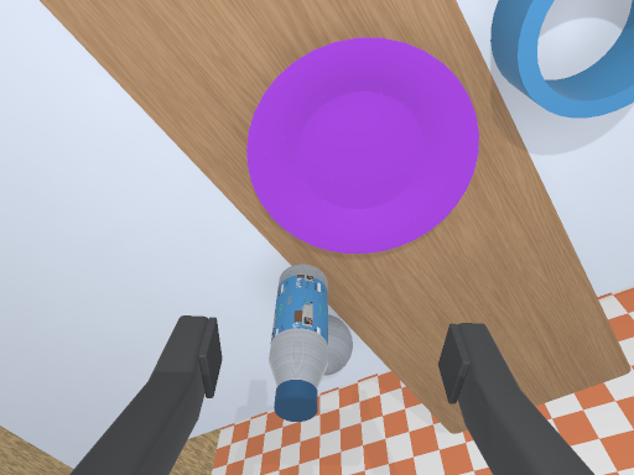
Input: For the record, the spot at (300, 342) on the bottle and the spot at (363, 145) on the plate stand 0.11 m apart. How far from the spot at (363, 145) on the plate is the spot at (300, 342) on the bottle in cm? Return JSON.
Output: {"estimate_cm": 11}
